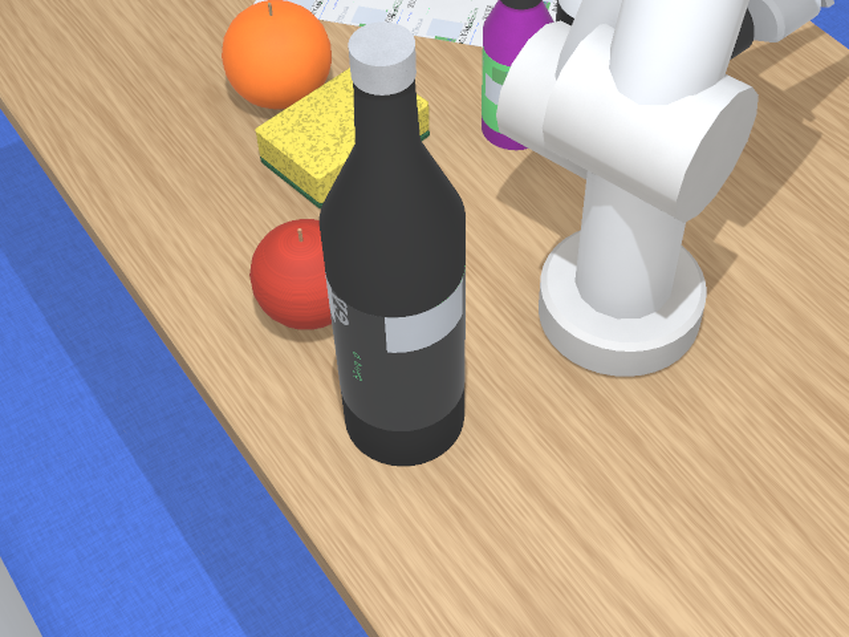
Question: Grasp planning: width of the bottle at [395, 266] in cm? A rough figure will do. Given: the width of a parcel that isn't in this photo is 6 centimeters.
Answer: 7 centimeters

